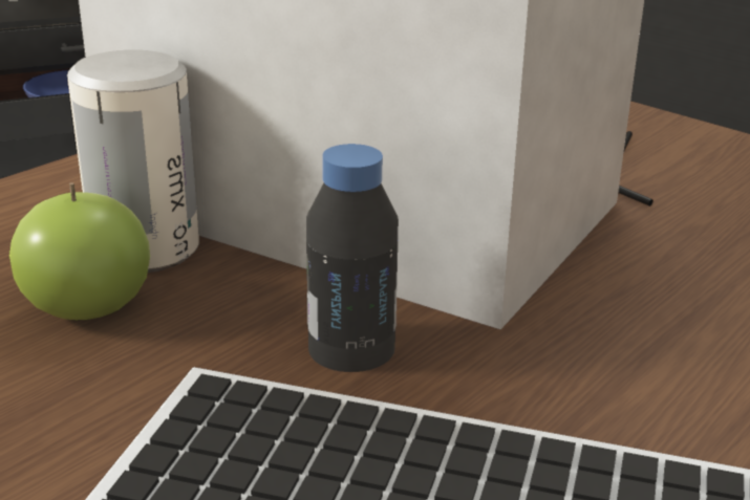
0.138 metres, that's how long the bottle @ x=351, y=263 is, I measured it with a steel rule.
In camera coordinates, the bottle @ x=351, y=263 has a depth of 0.599 metres.
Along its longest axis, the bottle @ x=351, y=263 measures 0.138 metres.
